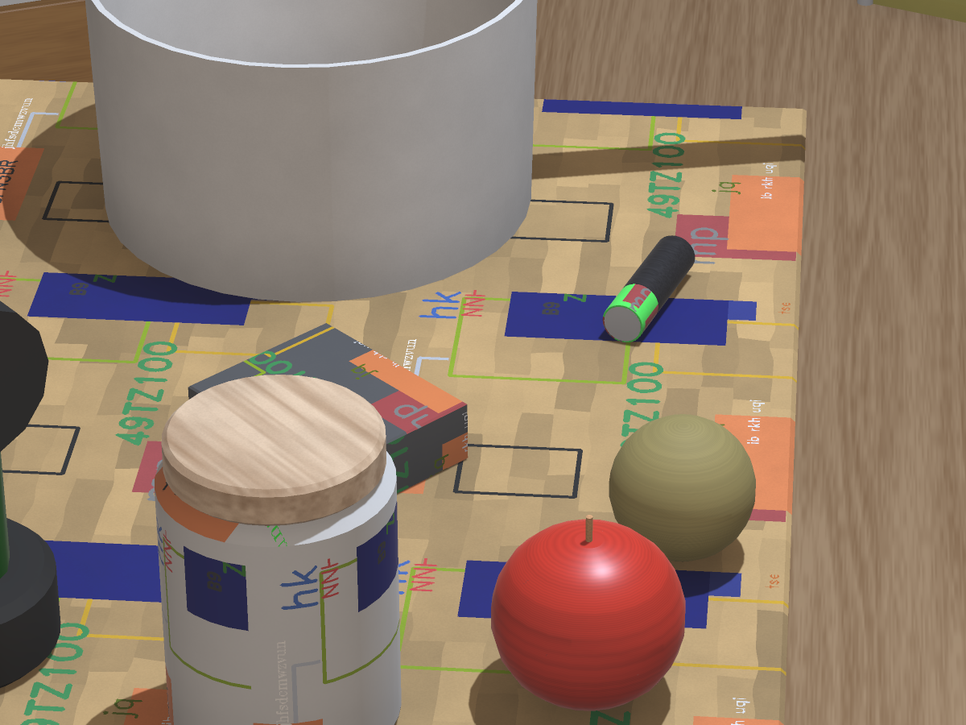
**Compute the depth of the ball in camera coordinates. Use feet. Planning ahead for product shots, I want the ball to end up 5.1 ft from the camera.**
4.6 ft

